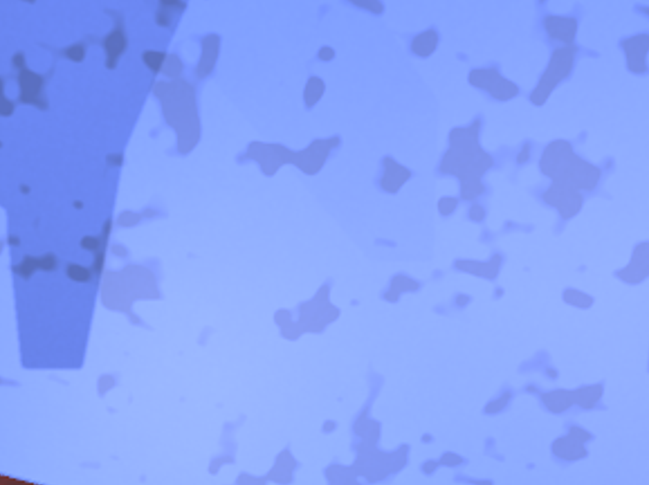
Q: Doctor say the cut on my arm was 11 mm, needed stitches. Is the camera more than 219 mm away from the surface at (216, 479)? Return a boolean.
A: false
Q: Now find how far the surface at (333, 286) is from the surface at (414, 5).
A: About 38 mm, straight-line.
